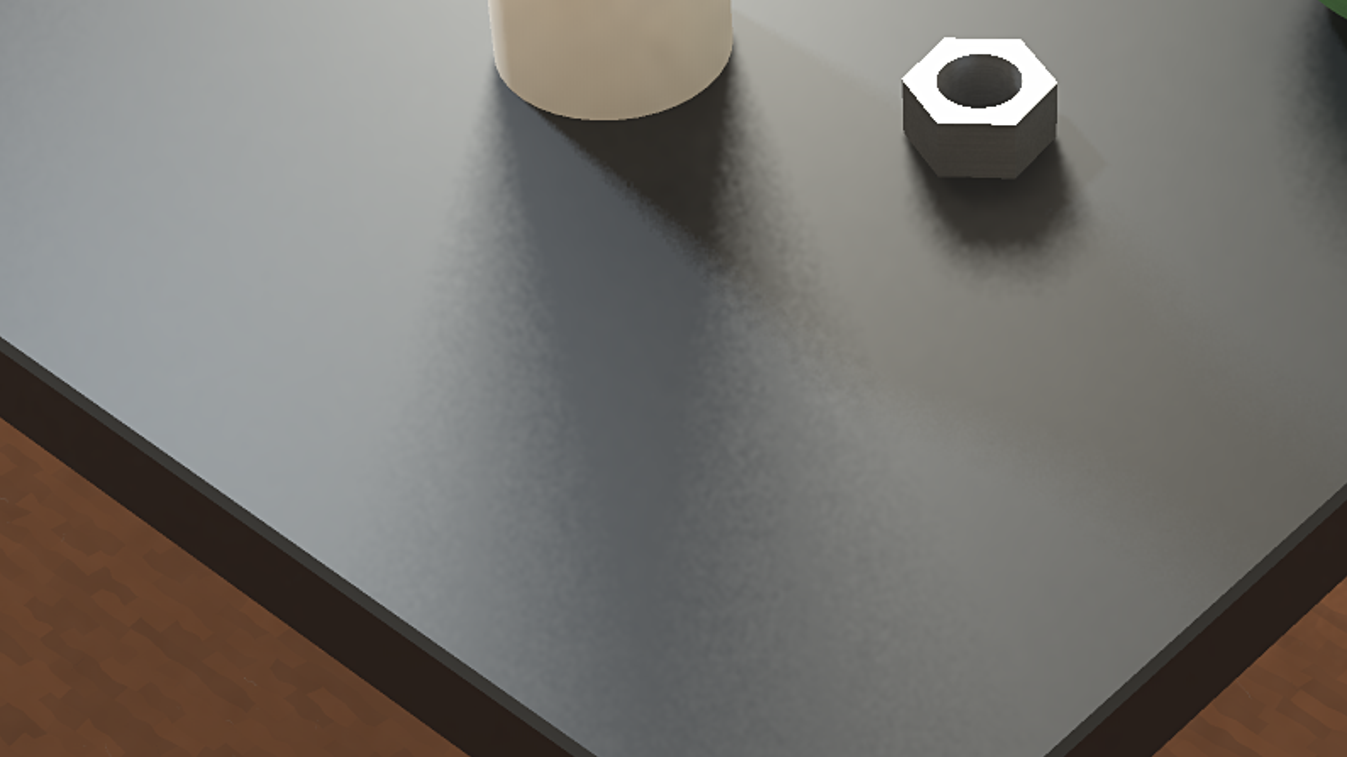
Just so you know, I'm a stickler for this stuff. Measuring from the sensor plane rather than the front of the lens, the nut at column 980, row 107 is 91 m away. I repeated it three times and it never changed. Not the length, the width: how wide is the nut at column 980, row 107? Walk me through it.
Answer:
91 m can't be right, so I'll go by the picture.
Distance ≈ 91.2 cm
Opposite edges: (903, 108), (1056, 108)
Apparent size = 1056 − 903 = 153 px
Focal length ≈ 3820 px
True size = distance × apparent size ÷ focal length = 91.2 × 153 ÷ 3820 = 3.7 cm
